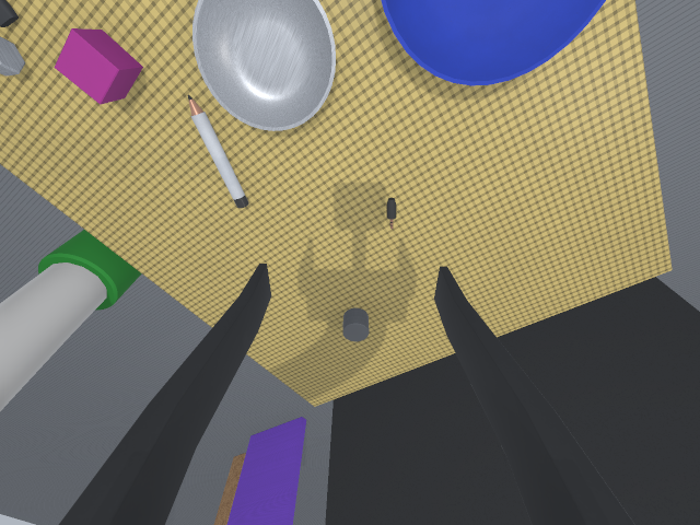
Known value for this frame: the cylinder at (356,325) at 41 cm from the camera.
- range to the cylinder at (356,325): 41 cm
